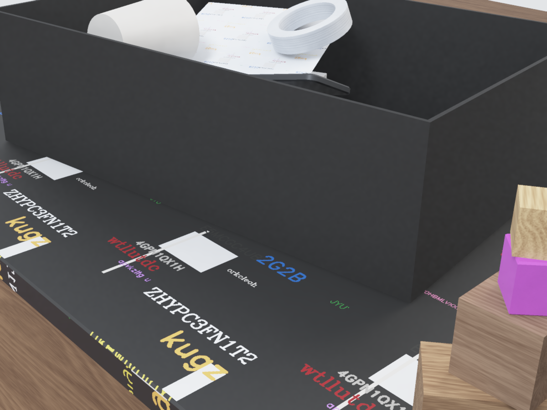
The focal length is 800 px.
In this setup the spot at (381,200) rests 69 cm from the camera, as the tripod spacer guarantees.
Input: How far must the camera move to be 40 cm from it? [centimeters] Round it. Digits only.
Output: 29
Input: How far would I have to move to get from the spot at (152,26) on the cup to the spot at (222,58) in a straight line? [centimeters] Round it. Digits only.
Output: 12
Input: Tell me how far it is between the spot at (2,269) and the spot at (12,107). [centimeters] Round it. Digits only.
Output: 30
